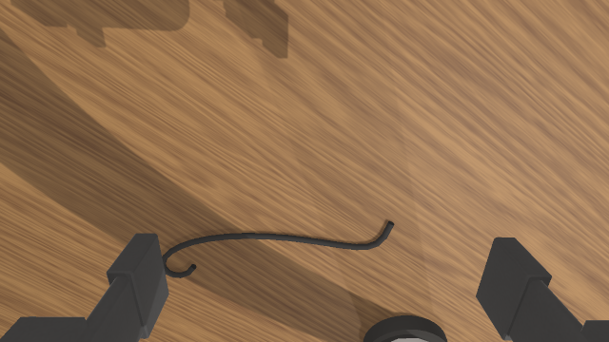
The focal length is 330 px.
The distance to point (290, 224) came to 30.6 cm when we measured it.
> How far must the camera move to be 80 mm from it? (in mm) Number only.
226
